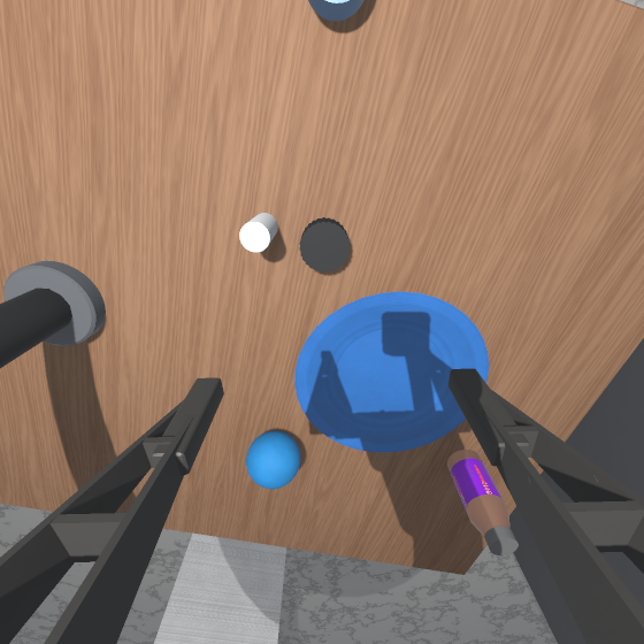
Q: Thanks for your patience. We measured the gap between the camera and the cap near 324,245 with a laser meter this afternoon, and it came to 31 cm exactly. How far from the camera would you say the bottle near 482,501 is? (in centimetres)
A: 38.8cm
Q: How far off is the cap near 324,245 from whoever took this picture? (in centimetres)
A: 31cm
